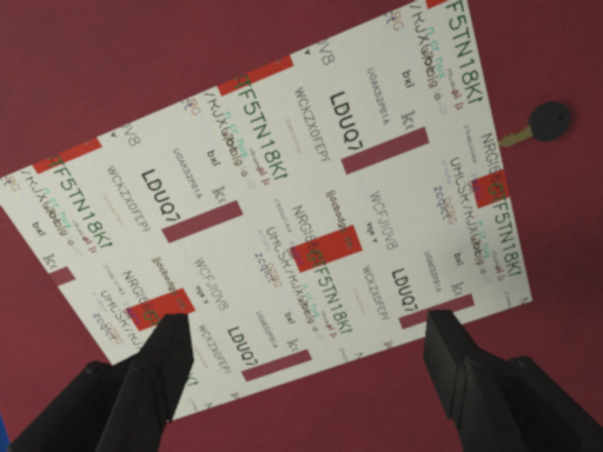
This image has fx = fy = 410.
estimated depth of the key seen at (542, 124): 9.5 in.
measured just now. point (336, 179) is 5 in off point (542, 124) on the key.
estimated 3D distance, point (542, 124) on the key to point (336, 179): 5 in.
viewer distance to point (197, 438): 13.2 in.
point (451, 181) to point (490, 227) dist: 1.7 in.
